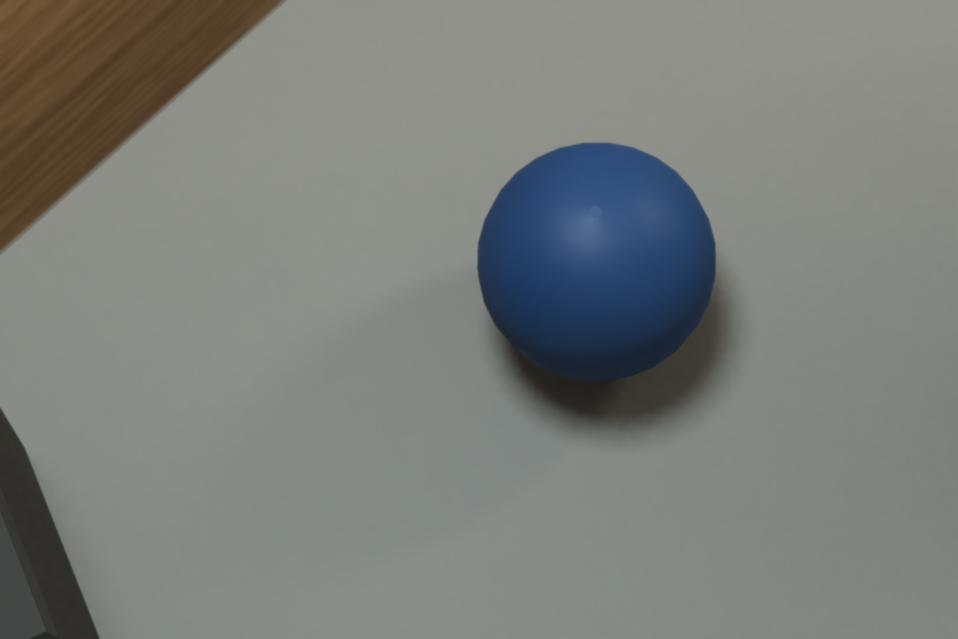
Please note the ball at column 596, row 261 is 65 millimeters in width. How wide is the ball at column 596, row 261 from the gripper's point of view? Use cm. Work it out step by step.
Physical size = 6.5 cm (from the question)
There's nothing to calculate: the width is 6.5 cm.
